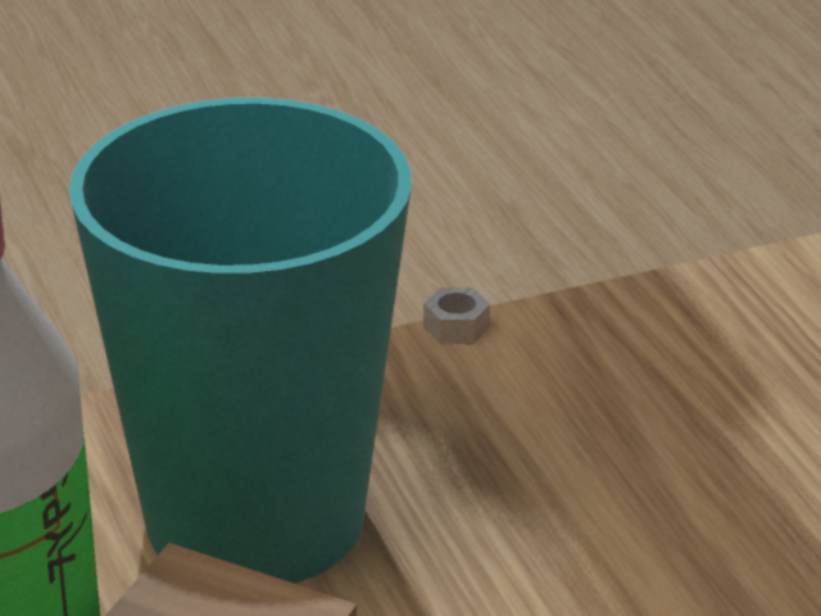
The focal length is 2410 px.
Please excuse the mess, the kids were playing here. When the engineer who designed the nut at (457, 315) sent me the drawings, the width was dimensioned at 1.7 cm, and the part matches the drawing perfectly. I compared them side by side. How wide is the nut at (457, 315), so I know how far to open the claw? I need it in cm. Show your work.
Real span ~ 1.7 cm (given)
Answer: 1.7 cm
